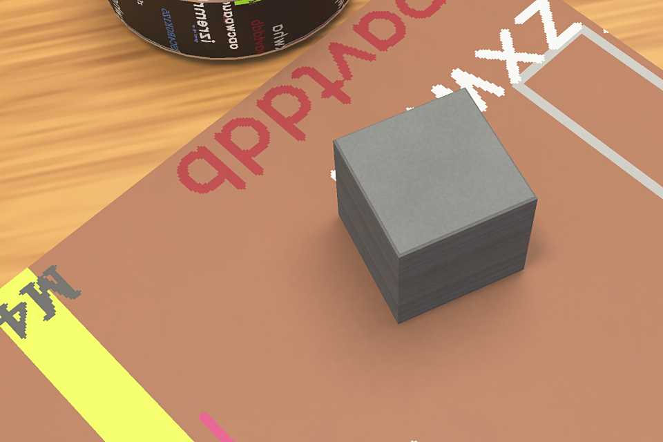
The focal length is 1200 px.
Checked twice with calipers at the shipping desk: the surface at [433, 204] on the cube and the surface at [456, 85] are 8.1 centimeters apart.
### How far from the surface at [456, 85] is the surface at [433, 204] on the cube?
8.1 centimeters

